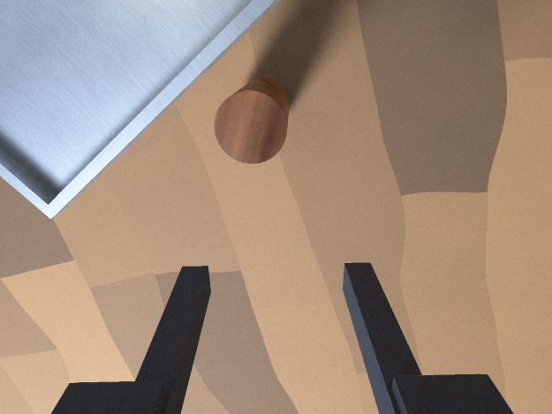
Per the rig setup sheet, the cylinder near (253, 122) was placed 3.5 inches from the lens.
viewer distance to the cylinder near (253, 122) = 3.5 inches
